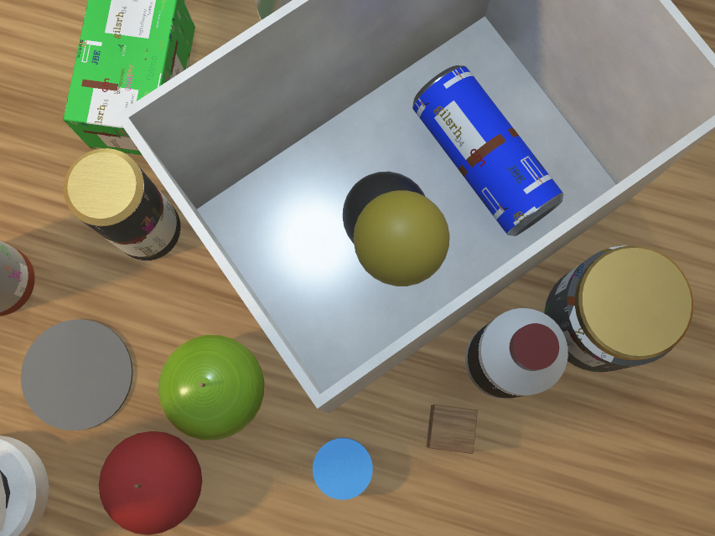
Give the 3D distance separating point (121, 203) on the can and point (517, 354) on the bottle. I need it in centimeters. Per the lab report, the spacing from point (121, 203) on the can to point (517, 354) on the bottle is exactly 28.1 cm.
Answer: 28.1
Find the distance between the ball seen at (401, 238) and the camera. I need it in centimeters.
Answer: 59.4
